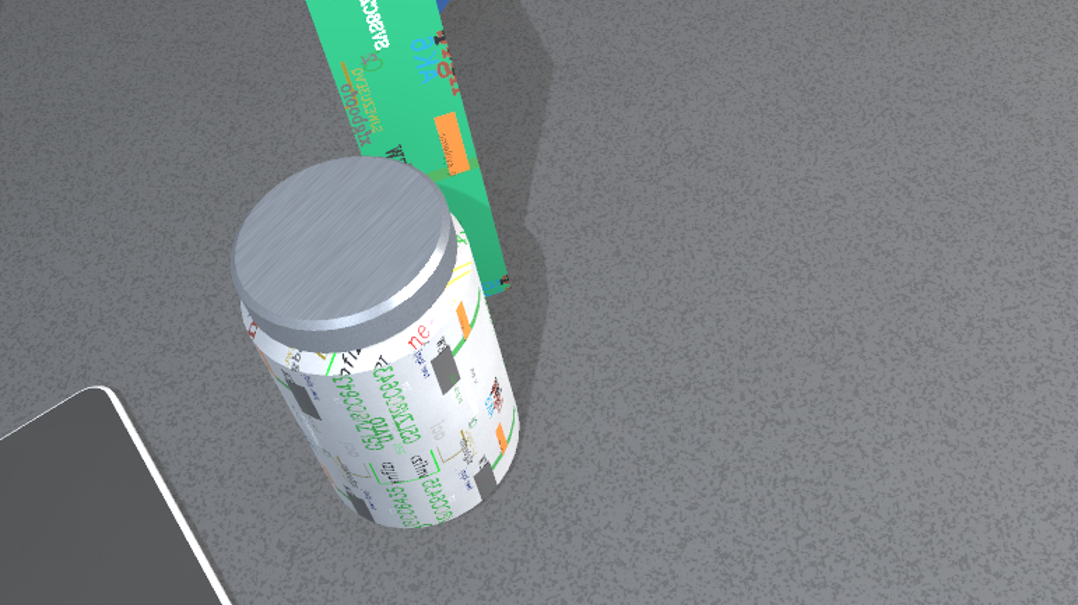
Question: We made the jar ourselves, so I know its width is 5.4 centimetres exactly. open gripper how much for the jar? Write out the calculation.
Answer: True span = 5.4 cm (as stated)
No estimate is needed, so the answer is 5.4 cm.
